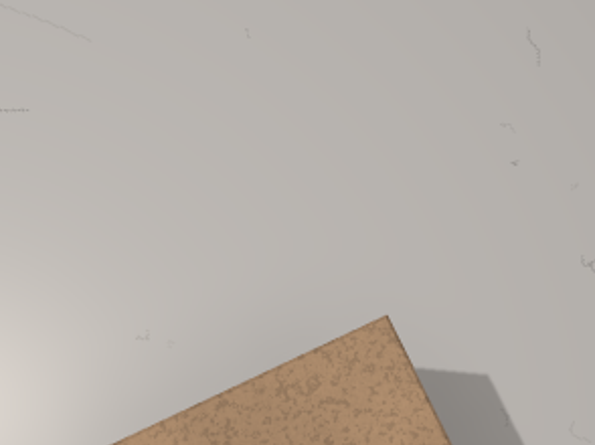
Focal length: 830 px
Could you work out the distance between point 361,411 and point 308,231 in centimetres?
10.3
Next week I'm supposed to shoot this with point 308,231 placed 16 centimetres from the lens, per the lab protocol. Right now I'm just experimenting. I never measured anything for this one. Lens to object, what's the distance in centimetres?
26.1
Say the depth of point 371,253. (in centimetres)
25.9
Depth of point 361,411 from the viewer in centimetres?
16.4
